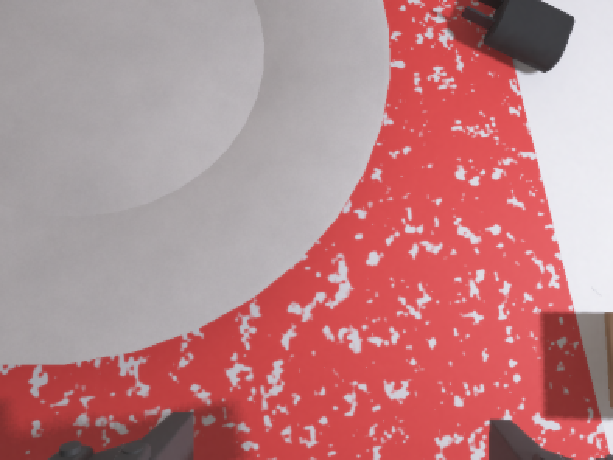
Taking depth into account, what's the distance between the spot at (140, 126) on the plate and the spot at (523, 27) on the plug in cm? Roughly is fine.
18 centimeters
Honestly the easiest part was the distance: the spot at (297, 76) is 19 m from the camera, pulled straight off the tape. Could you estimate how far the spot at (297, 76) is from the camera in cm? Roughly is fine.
It looks closer to 19 centimeters, so I'd double-check that 19 m.
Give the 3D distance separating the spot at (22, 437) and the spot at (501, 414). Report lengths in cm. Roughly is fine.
19 centimeters
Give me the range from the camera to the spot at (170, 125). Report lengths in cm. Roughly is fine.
19 centimeters
